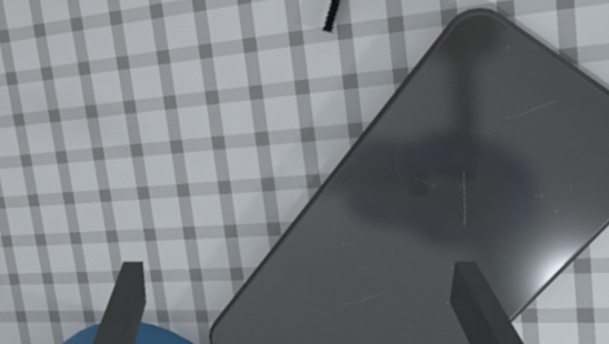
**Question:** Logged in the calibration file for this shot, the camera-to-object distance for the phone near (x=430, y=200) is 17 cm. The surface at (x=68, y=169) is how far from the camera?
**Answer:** About 20 cm.

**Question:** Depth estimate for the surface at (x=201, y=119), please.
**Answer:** About 18.7 cm.

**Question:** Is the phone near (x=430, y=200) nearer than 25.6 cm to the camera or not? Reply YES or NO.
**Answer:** YES.

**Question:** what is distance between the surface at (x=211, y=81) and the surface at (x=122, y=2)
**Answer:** About 3.7 cm.

